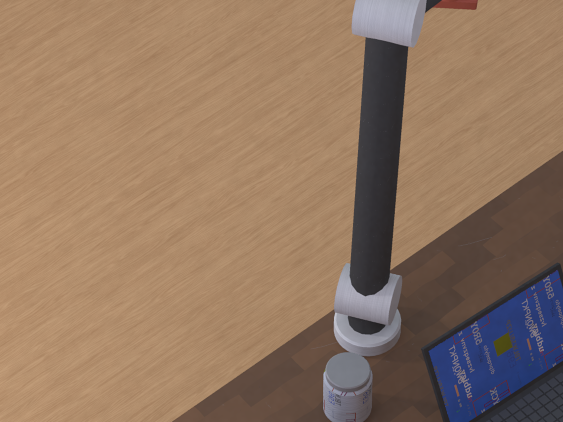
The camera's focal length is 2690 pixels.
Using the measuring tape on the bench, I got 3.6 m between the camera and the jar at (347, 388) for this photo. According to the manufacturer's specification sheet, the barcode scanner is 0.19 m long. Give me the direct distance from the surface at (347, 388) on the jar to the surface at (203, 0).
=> Approximately 1.51 m
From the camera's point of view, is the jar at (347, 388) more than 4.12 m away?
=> No
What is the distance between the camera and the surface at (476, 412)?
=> Approximately 3.65 m
